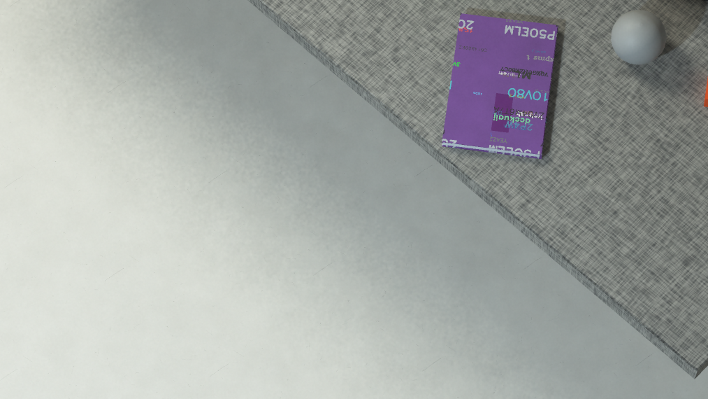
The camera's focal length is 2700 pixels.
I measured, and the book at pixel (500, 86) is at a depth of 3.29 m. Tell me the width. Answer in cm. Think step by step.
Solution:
Depth = 329.0 cm (from the question)
Edges: (451, 79), (549, 92)
Apparent size = √((549 − 451)² + (92 − 79)²) = 99 px
Actual size = depth × apparent size ÷ focal length = 329.0 × 99 ÷ 2700 = 12.1 cm
